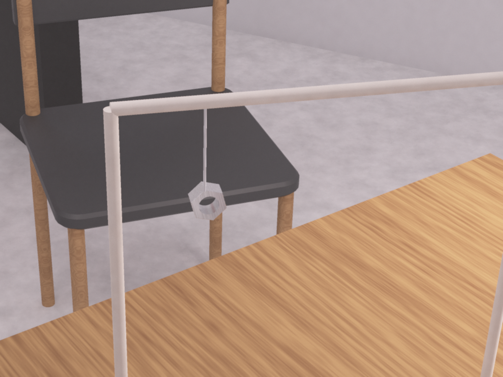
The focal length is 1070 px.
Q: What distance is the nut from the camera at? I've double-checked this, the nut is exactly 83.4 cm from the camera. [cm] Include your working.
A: Distance = 83.4 cm (from the question)
Answer: 83.4 cm
